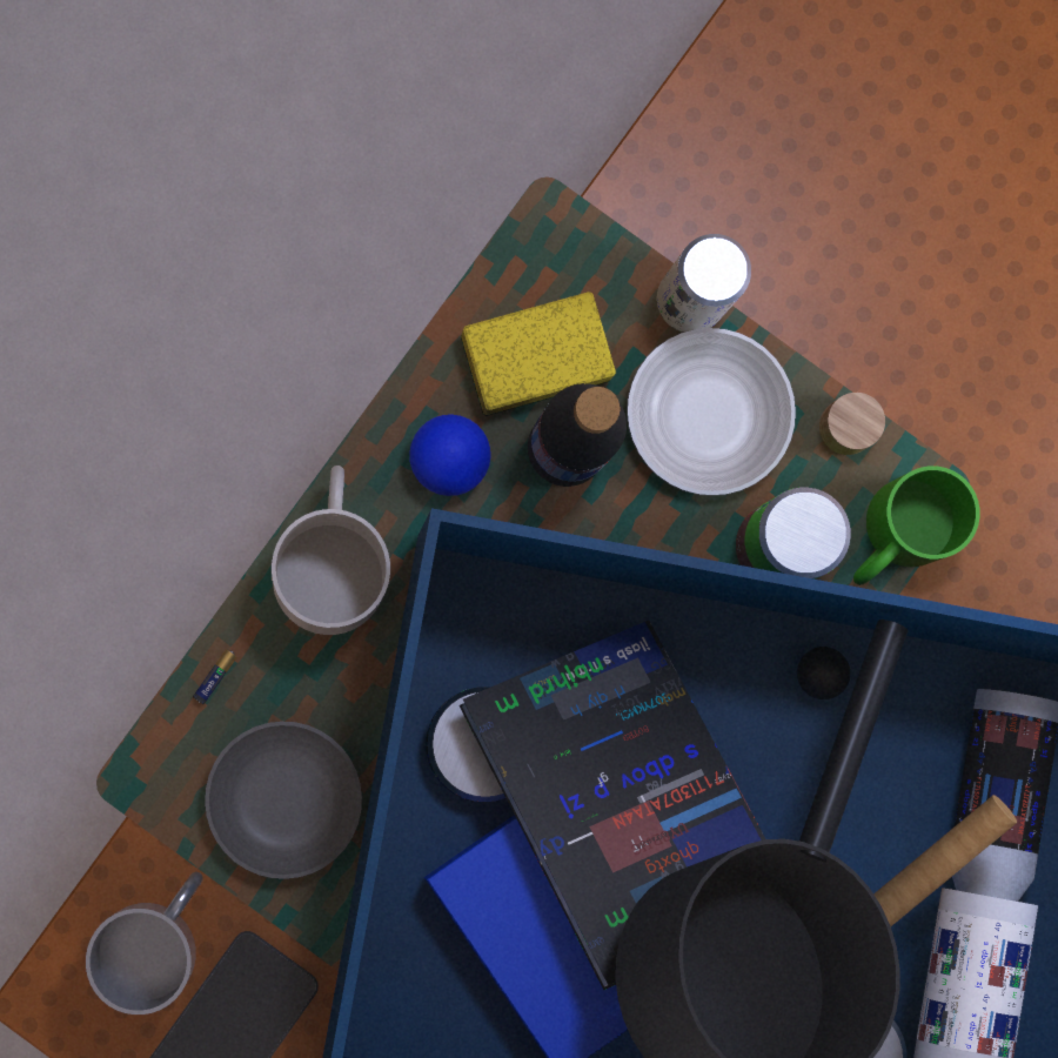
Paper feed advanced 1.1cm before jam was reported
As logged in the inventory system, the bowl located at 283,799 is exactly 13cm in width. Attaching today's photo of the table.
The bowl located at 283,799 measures 13cm across.
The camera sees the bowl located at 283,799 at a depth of 252cm.
